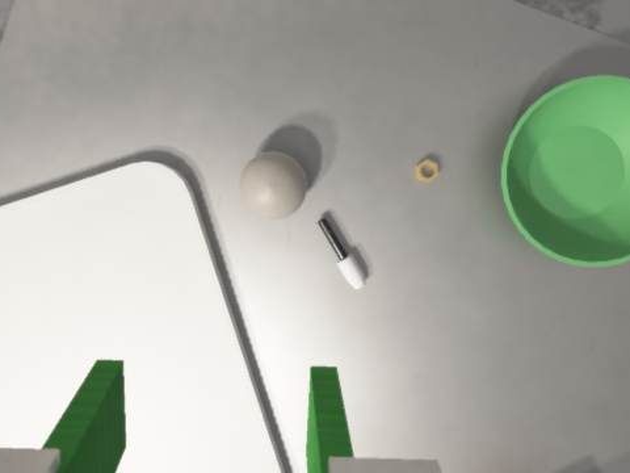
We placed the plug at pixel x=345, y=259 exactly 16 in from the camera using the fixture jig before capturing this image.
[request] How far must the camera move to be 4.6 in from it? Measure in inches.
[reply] 11.4 in.
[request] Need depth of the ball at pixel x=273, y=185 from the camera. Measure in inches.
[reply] Approximately 14.6 in.
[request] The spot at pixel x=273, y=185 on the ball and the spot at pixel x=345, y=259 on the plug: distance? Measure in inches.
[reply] Approximately 2.9 in.
